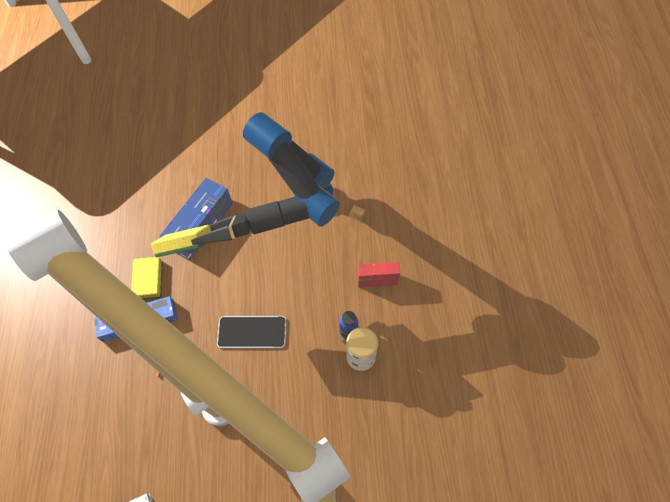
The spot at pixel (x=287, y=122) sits 152.6 centimetres from the camera.
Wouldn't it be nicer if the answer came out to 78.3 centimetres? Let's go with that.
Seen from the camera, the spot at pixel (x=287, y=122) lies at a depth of 152.6 centimetres.
